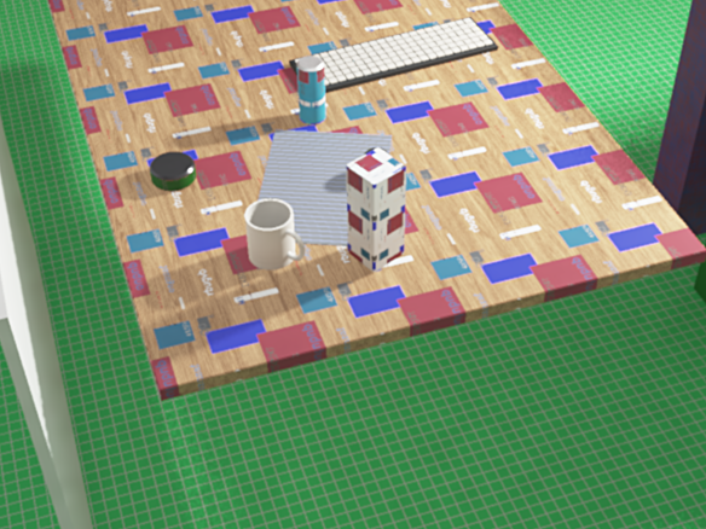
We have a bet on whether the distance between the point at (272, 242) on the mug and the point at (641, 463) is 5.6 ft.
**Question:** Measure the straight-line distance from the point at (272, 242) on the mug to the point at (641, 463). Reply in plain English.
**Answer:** Somewhere around 4.4 ft.

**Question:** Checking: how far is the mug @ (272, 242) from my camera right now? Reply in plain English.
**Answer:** Estimated at 6.4 ft.

